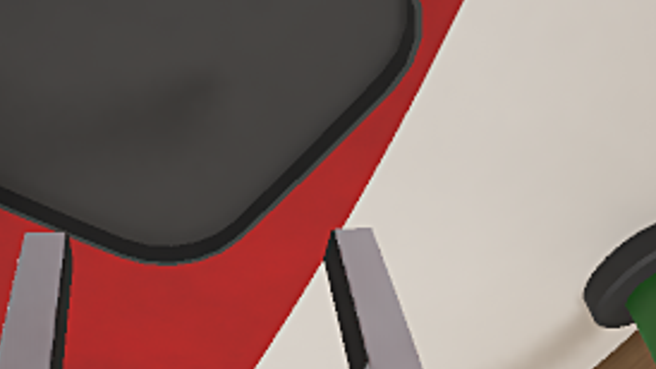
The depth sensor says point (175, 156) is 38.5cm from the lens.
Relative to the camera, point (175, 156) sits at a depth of 38.5cm.
